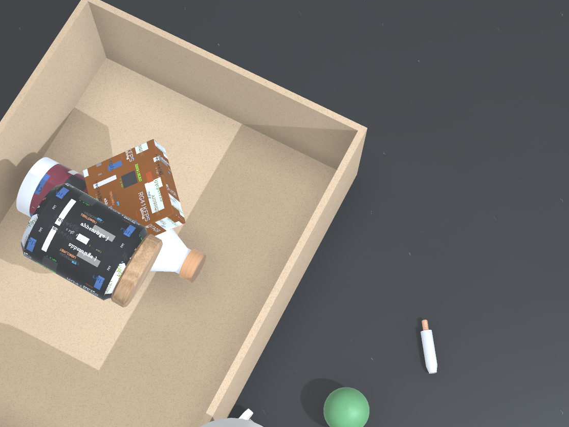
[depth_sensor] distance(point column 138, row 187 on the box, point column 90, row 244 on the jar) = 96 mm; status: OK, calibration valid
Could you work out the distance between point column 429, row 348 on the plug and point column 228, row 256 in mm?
210 mm
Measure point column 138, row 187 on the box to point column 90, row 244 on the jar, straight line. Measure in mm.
96 mm
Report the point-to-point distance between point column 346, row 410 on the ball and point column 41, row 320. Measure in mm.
300 mm
